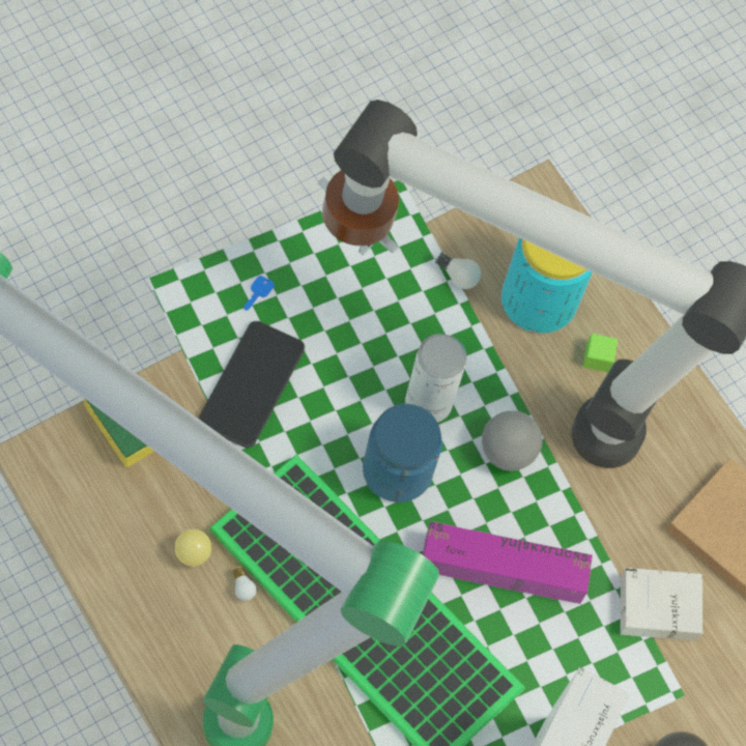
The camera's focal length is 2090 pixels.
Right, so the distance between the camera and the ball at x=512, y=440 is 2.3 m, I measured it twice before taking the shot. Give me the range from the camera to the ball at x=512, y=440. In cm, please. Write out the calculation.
Depth = 230.0 cm (your figure)
No estimate is needed, so the answer is 230.0 cm.
